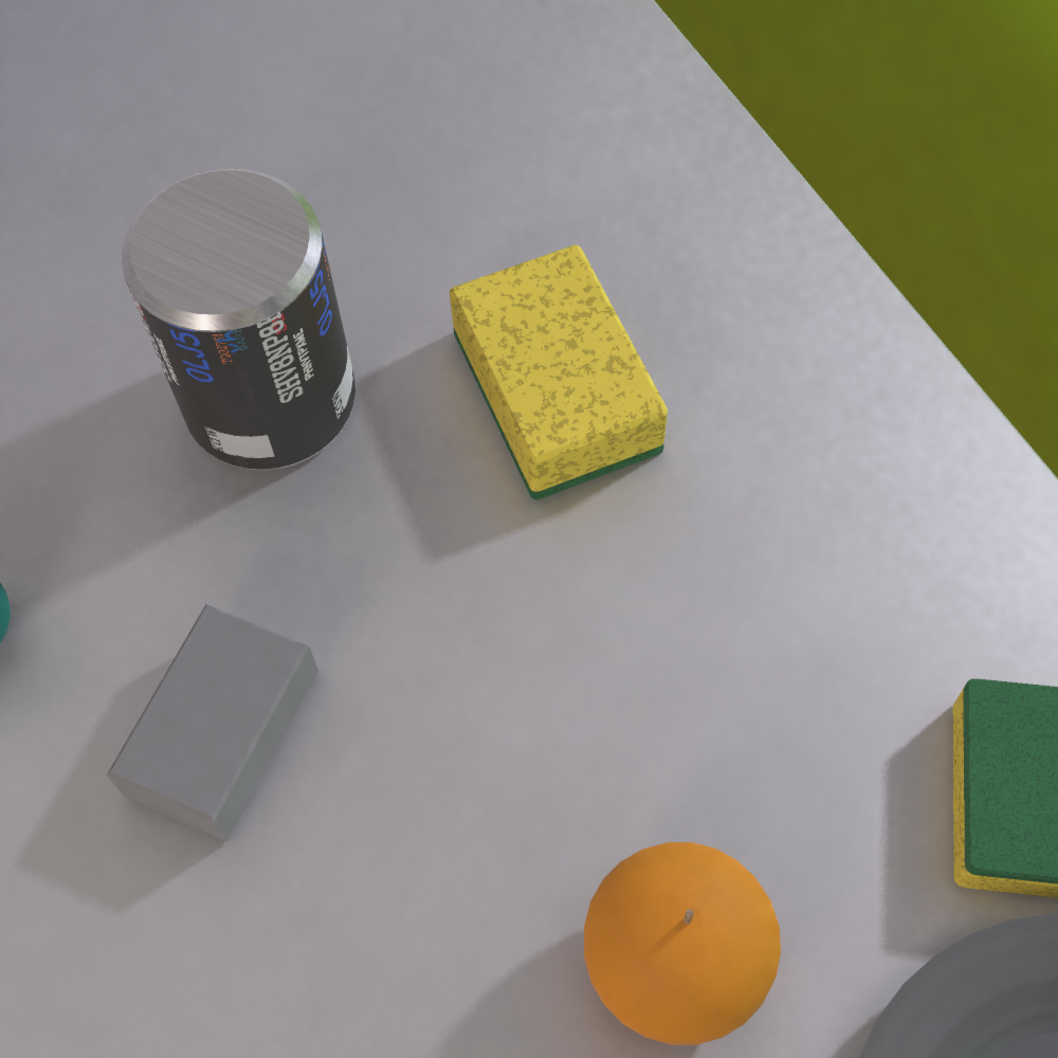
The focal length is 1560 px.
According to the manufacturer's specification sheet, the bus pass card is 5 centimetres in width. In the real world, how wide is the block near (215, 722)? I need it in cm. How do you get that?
Depth ~ 58.4 cm
Edges: (157, 689), (274, 752)
Size in the image = sqrt((274 - 157)**2 + (752 - 689)**2) = 133 px
Physical size = depth * size in the image / focal length = 58.4 * 133 / 1560 = 5.0 cm
